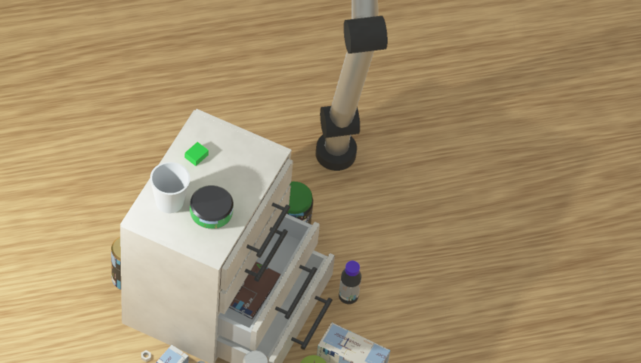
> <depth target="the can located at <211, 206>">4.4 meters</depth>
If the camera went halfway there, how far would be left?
It works out to 2.2 meters.
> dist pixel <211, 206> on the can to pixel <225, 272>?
Straight line: 0.13 meters.
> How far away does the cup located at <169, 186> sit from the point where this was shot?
4.44 meters.
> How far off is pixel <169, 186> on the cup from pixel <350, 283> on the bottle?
0.48 meters
